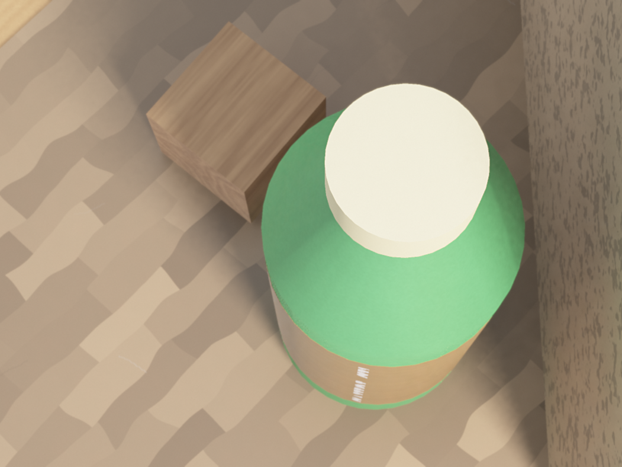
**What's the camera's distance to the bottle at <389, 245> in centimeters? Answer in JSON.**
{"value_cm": 23.7}

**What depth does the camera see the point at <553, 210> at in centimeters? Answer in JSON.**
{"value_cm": 36.6}

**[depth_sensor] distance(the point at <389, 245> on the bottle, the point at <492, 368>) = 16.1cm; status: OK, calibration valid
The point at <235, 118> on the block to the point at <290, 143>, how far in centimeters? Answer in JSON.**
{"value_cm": 1.7}

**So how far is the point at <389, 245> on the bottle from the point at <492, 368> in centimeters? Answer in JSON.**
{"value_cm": 16.1}

